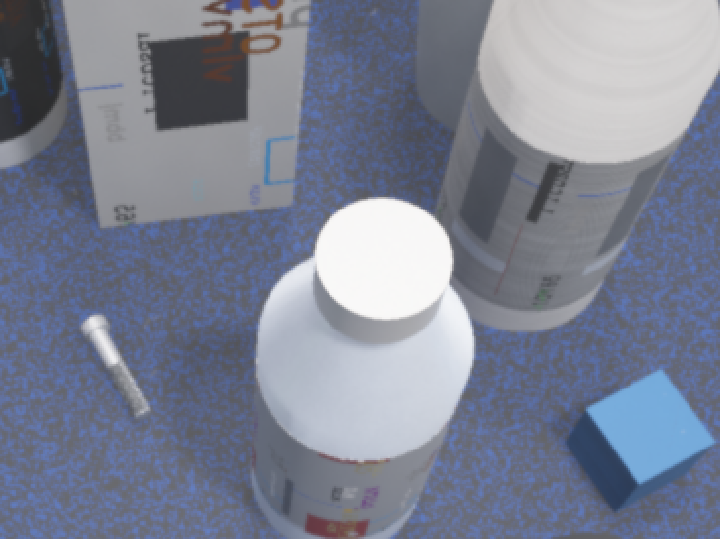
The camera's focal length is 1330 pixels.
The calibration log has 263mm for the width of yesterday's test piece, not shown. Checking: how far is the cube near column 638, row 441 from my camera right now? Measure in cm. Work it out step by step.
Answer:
Real size ≈ 3.6 cm
Opposite edges: (589, 474), (687, 405)
Size in the image = sqrt((687 - 589)^2 + (474 - 405)^2) = 120 px
Distance from the camera = focal length * real size / size in the image = 1330 * 3.6 / 120 = 39.9 cm
